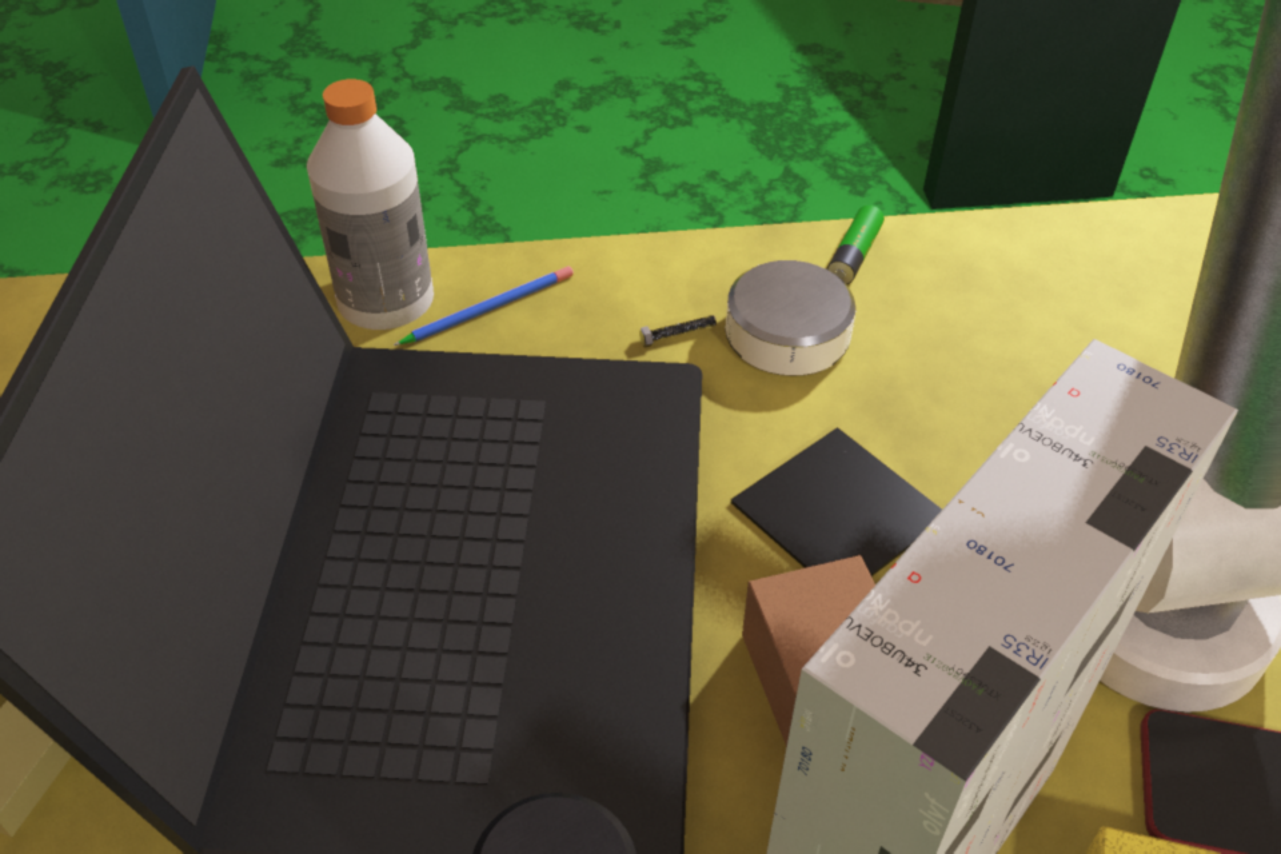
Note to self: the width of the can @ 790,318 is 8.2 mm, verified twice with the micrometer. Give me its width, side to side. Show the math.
8.2 mm can't be right, so I'll go by the picture.
Distance ~ 83.9 cm
Opposite edges: (726, 318), (853, 318)
Size in the image = 853 - 726 = 127 px
Focal length ~ 1280 px
Real size = distance * size in the image / focal length = 83.9 * 127 / 1280 = 8.3 cm
